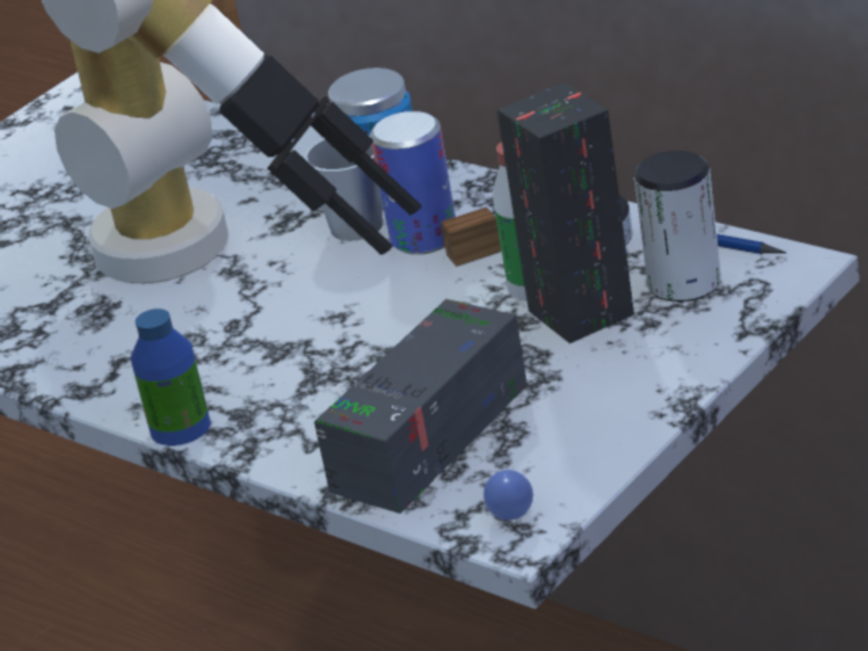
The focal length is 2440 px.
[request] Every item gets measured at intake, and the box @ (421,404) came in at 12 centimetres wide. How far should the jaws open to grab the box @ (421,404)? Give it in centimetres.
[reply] 12 centimetres
